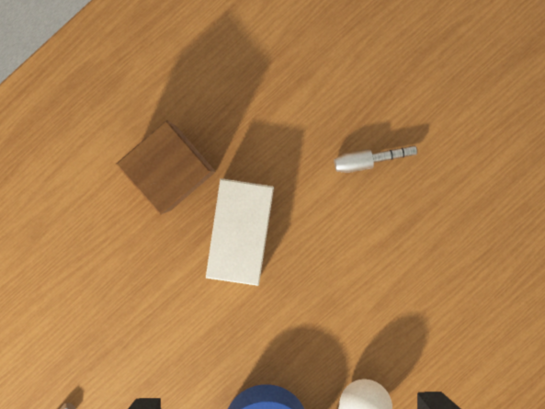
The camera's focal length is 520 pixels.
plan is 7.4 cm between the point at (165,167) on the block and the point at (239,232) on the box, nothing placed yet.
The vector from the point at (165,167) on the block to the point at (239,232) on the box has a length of 6 cm.
